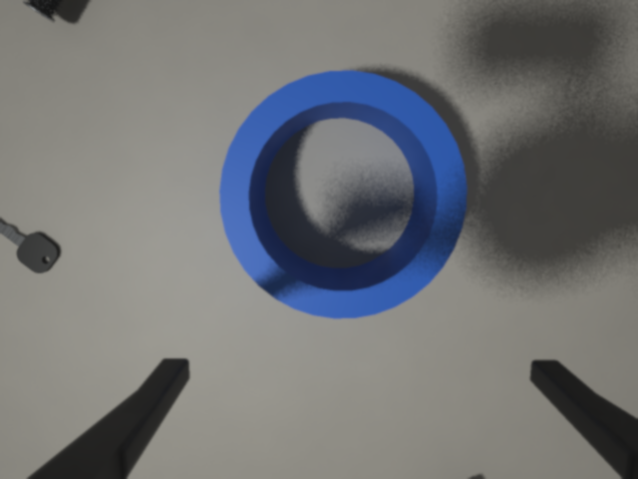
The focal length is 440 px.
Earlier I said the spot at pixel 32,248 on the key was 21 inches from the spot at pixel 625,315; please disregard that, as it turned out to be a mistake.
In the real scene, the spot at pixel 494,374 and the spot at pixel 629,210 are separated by 4 inches, point to point.
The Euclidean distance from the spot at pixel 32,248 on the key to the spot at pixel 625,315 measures 12 inches.
